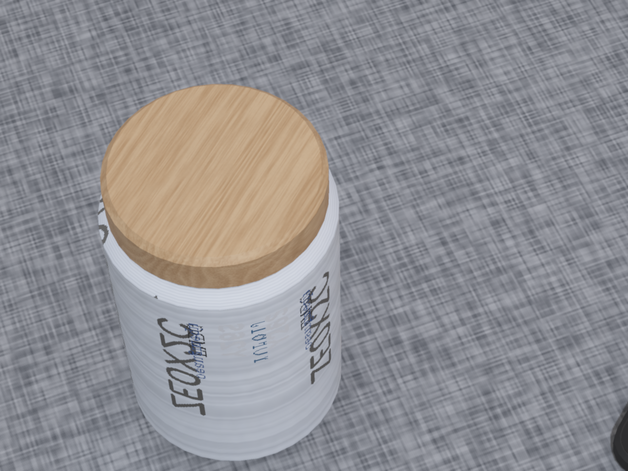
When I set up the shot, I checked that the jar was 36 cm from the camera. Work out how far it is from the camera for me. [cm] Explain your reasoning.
Depth = 36.0 cm (from the question)
So the depth is 36.0 cm.
